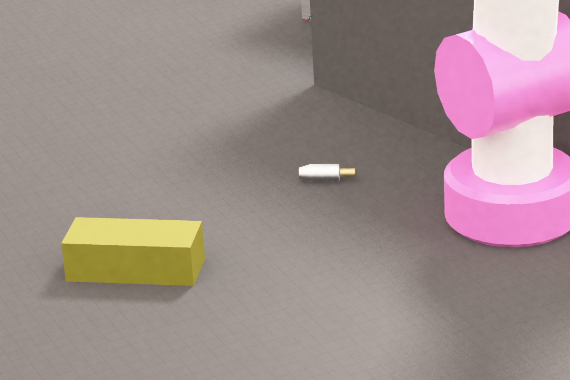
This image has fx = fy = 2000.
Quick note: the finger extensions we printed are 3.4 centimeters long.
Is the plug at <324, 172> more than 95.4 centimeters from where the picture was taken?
yep
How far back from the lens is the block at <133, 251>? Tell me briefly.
Along the camera's viewing axis, the block at <133, 251> is 117.1 centimeters out.
